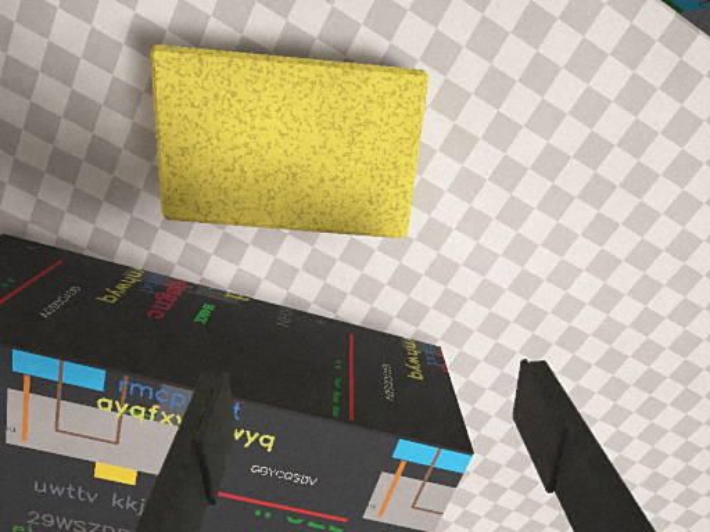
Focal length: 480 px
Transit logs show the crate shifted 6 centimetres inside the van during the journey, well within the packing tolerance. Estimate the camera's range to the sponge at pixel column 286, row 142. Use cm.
17 centimetres

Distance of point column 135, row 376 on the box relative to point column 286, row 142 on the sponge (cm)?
10 centimetres

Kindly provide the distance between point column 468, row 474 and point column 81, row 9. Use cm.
29 centimetres

